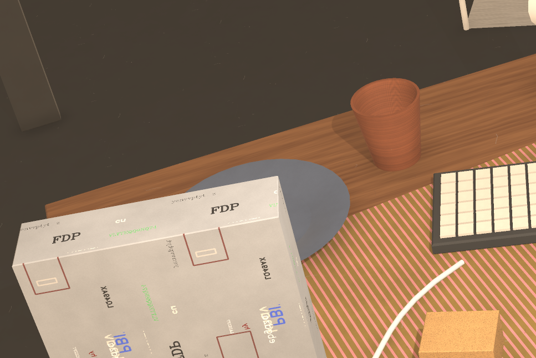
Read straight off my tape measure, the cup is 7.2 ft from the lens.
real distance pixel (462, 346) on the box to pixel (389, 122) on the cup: 1.5 ft
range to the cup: 7.2 ft
